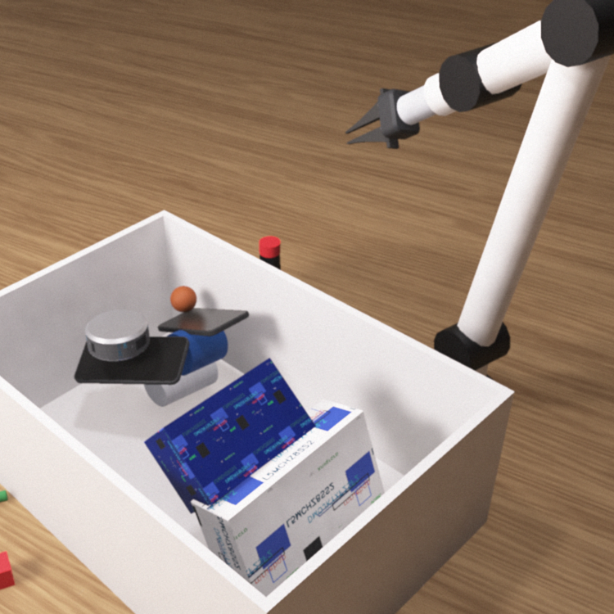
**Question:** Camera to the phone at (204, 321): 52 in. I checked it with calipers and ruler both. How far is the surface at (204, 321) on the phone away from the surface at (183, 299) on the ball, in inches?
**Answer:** 3.2 in

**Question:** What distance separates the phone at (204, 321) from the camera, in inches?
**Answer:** 52 in

